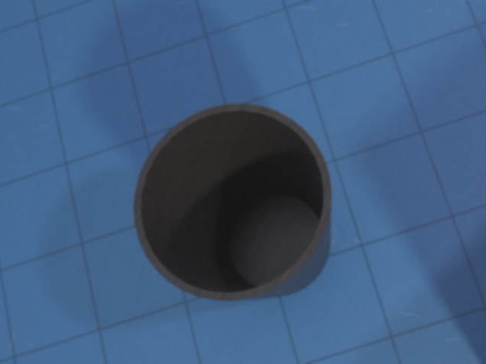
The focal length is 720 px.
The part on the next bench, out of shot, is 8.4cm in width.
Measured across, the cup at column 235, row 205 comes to 7.6cm.
